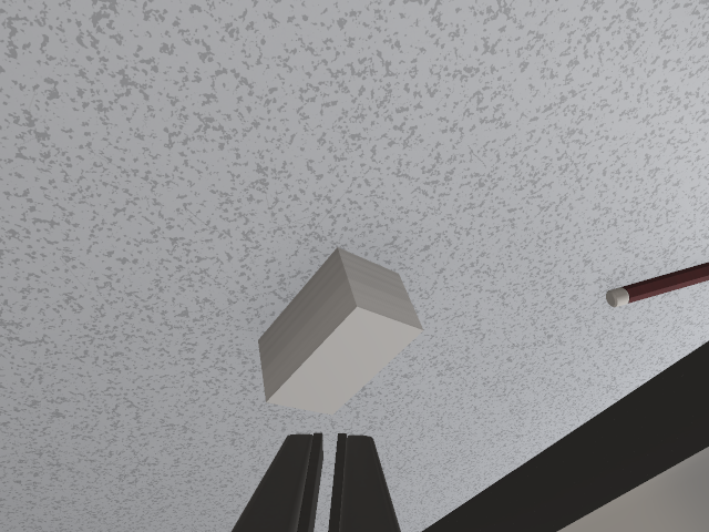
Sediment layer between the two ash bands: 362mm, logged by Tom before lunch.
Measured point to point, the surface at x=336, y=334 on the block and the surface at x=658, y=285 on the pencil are 214mm apart.
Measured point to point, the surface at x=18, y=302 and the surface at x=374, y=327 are 150mm apart.
